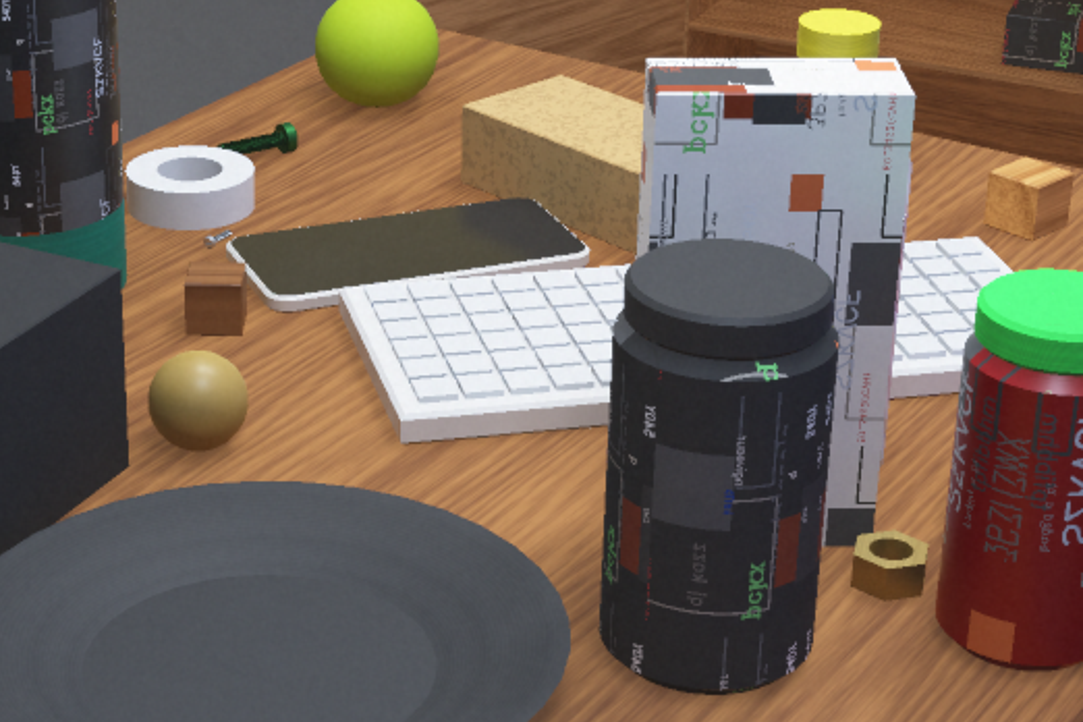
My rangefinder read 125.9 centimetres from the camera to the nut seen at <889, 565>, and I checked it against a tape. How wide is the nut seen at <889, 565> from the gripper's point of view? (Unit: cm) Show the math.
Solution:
Distance = 125.9 cm (from the question)
Edges: (852, 562), (925, 570)
Apparent span = √((925 − 852)² + (570 − 562)²) = 73 px
Focal length ≈ 2680 px
Physical span = distance × apparent span ÷ focal length = 125.9 × 73 ÷ 2680 = 3.4 cm
